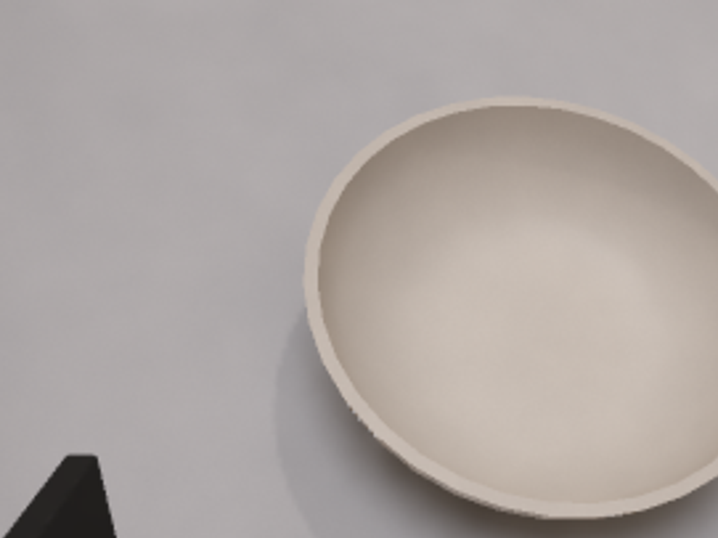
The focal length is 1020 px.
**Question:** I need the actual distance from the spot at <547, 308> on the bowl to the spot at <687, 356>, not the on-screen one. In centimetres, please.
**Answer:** 3.8cm

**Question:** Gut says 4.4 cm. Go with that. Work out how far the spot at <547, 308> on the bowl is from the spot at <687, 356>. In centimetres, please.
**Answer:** 3.8cm

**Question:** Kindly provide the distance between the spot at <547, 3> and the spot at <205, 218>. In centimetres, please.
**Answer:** 13.6cm

